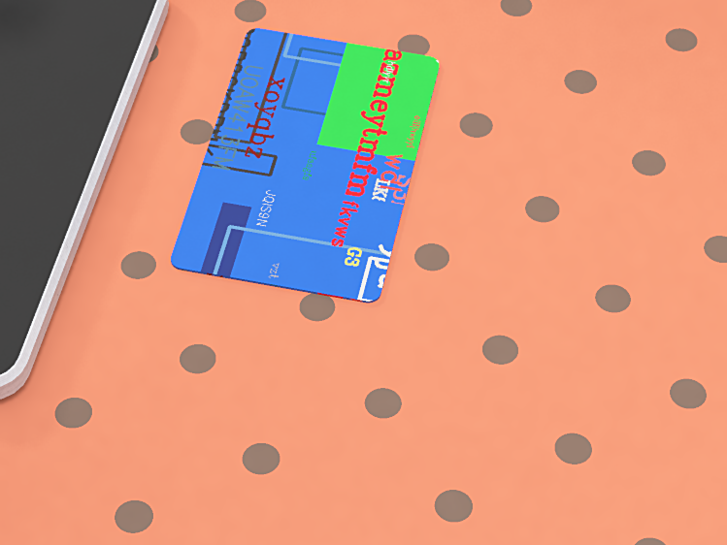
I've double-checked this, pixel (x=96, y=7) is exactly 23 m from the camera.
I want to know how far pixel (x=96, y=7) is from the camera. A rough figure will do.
About 23 inches, going by the photo. Is 23 m a typo?
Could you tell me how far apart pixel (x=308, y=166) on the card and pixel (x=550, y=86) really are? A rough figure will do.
3 inches
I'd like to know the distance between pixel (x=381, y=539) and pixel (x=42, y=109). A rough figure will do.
6 inches
